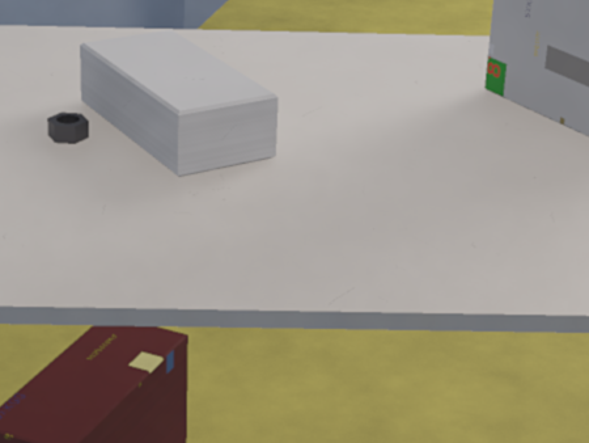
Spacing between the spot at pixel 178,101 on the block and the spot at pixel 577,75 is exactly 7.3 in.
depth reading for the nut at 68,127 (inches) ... 25
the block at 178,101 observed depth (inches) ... 23.9
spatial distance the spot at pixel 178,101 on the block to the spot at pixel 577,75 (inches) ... 7.3
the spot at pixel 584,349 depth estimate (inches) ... 45.5
